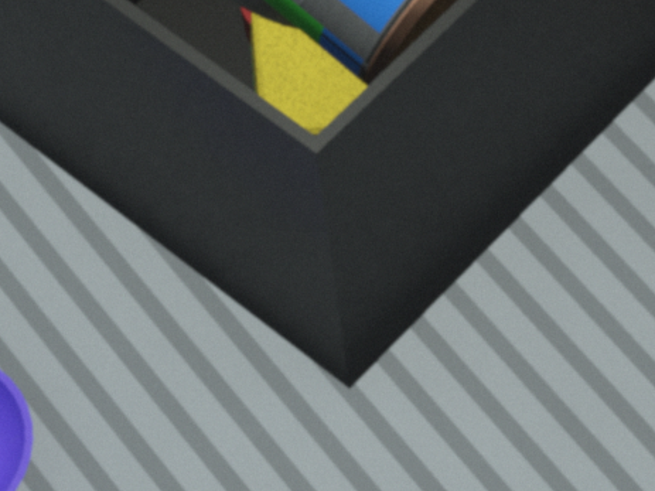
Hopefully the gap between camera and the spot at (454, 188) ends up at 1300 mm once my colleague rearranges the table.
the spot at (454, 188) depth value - 1067 mm.
